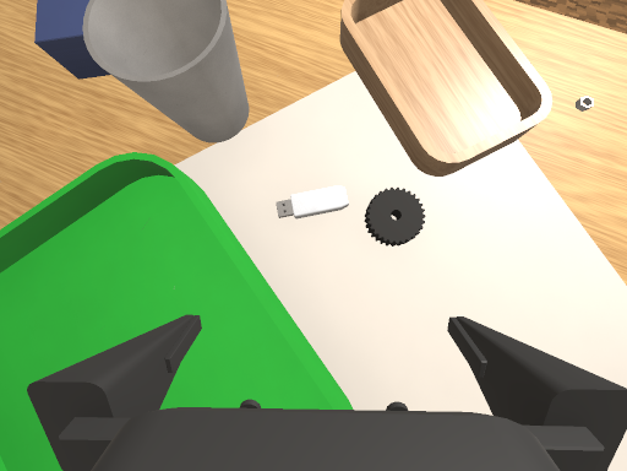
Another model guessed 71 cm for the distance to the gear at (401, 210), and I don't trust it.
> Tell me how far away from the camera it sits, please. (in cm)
20
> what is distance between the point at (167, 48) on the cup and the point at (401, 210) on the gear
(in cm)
20
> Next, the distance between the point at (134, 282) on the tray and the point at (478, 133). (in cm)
29
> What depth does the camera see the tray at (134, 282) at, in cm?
22
